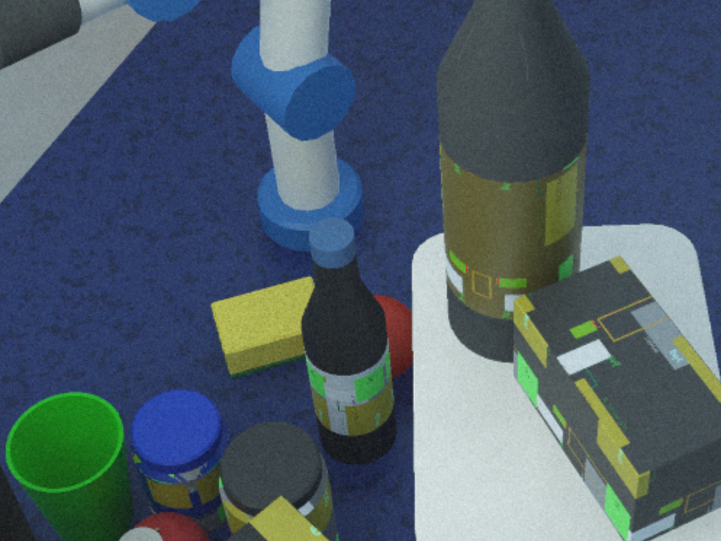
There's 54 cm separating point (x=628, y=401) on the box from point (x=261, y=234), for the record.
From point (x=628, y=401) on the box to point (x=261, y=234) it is 54 cm.
